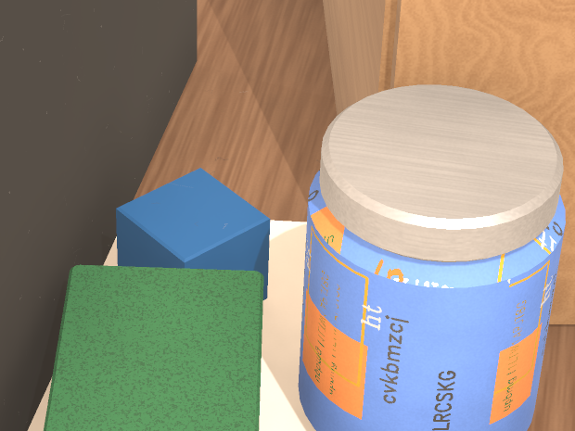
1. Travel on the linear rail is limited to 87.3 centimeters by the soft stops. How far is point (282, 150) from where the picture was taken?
~67.2 centimeters.
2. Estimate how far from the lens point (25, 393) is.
~54.1 centimeters.
